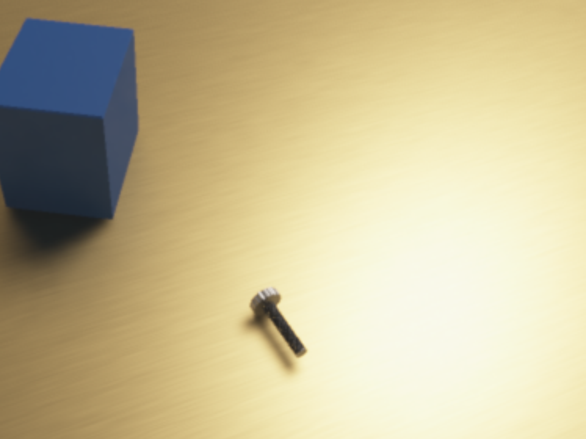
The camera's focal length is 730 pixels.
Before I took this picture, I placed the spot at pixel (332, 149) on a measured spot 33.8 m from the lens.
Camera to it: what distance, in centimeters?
It looks closer to 33.8 centimetres, so I'd double-check that 33.8 m.
